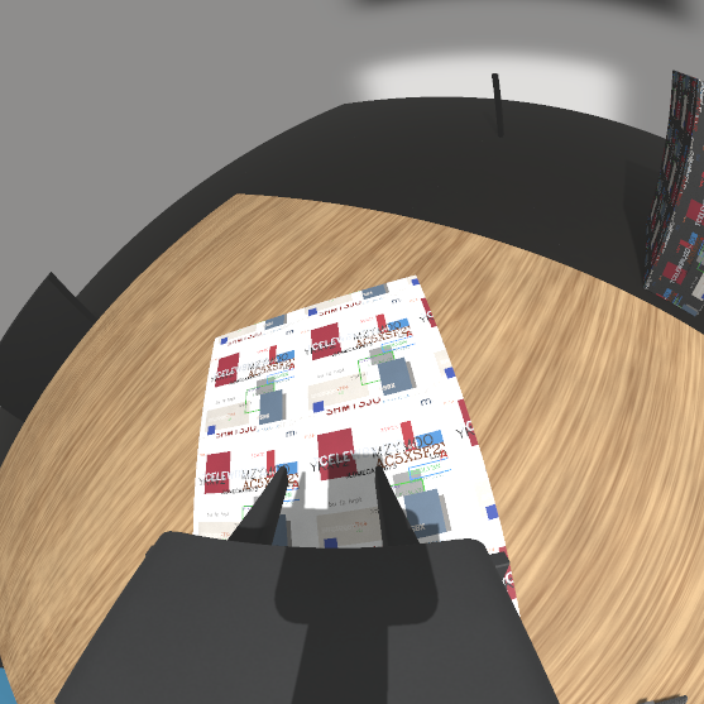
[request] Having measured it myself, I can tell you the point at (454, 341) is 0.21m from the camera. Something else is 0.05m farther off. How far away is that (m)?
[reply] 0.26m
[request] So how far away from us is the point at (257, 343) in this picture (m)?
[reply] 0.266m
